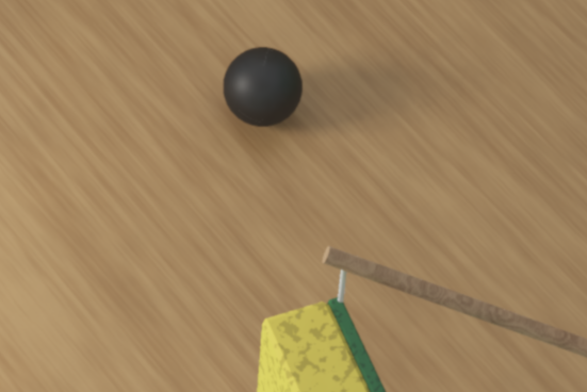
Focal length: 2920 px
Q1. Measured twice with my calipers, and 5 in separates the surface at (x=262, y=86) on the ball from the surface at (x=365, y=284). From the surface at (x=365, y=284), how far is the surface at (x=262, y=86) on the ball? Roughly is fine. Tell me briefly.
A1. Straight line: 5 in.

